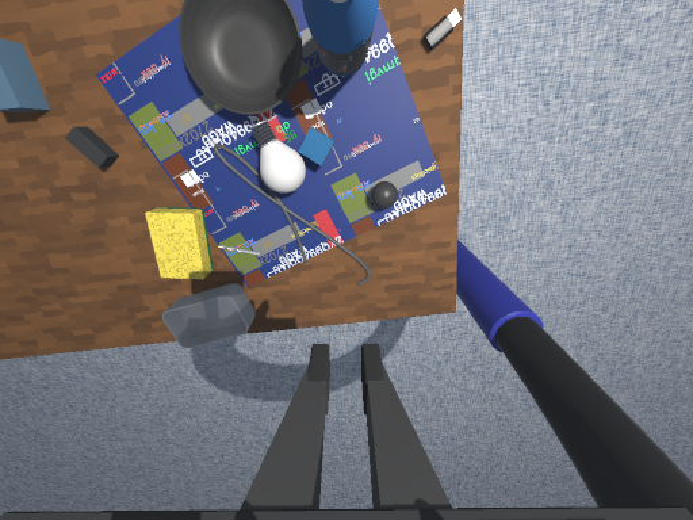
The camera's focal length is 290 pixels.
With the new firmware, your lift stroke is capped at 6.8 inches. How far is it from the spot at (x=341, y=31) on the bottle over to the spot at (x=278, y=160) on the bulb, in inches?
Roughly 6.2 inches.
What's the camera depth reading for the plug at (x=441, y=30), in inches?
Roughly 13.2 inches.
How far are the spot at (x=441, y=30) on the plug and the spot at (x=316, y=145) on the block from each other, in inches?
Roughly 7.6 inches.
